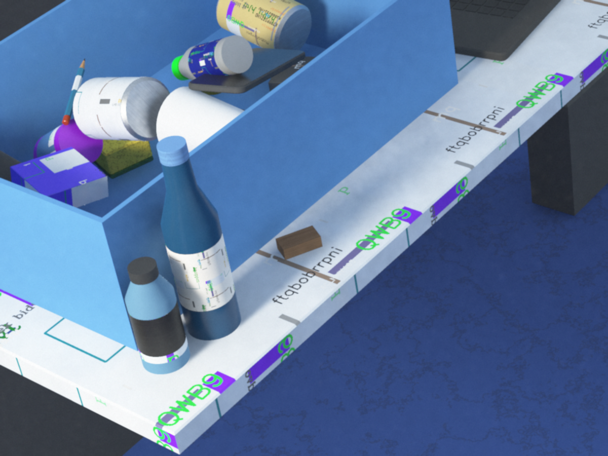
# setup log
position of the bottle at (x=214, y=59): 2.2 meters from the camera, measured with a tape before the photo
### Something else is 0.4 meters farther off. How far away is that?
2.6 meters

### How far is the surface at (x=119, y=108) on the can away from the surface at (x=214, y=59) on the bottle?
about 0.15 meters

